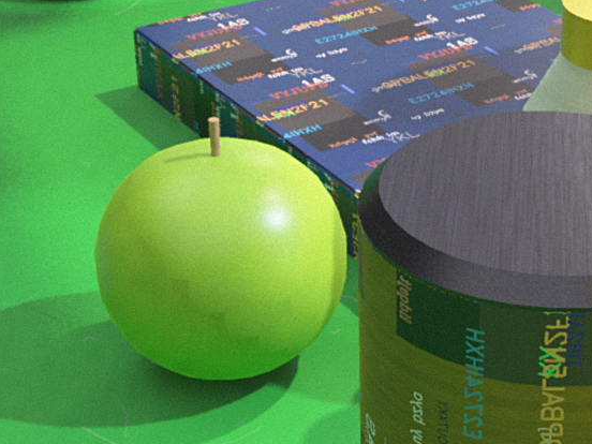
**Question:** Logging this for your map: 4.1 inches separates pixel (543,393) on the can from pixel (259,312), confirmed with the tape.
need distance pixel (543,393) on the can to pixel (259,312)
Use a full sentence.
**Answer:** Pixel (543,393) on the can and pixel (259,312) are 4.1 inches apart.

